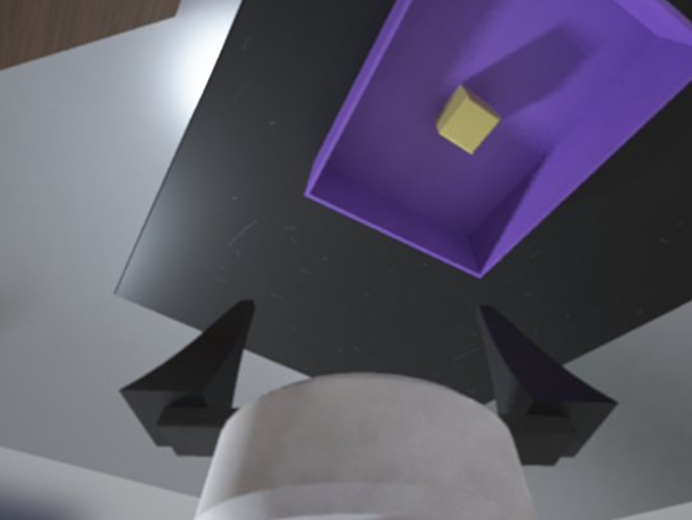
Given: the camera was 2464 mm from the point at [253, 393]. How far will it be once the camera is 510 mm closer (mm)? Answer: 1954 mm
